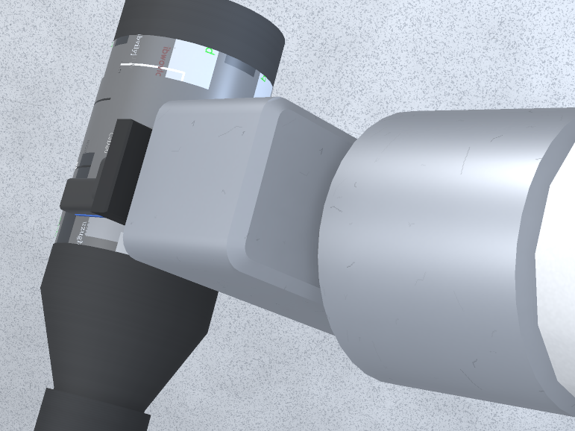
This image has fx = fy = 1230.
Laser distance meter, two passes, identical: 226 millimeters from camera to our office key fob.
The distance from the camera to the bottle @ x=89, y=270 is 326 millimeters.
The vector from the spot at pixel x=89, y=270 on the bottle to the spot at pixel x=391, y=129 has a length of 102 millimeters.
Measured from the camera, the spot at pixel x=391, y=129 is 266 millimeters away.
